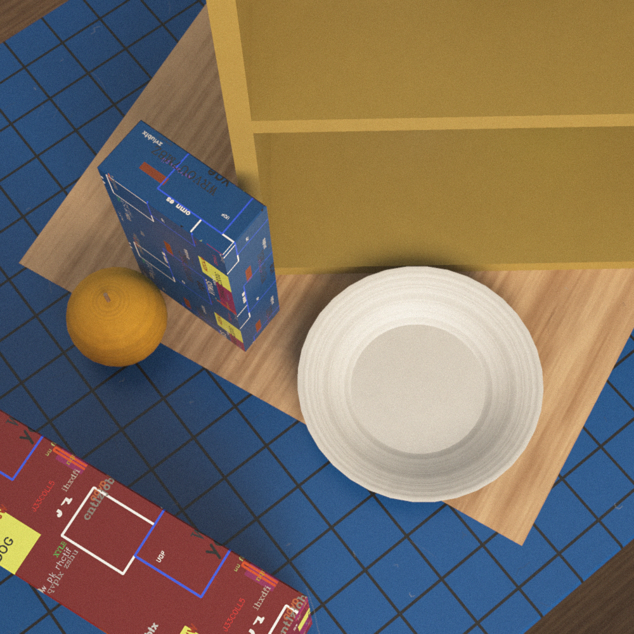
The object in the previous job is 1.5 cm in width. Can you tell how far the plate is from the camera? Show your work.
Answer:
True span ≈ 15.3 cm
Edge pixels: (298, 380), (543, 387)
Span in the image = √((543 - 298)² + (387 - 380)²) = 245 px
Focal length ≈ 1110 px
Depth = focal length × true span / span in the image = 1110 × 15.3 / 245 = 69.3 cm
